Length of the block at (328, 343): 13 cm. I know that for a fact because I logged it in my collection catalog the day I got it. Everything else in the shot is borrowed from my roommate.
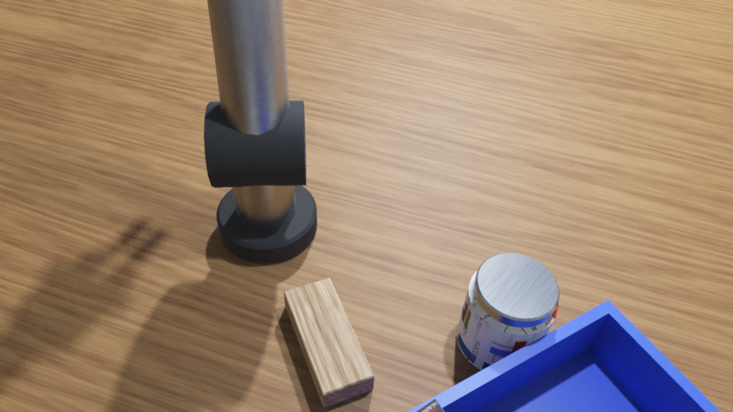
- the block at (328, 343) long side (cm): 13
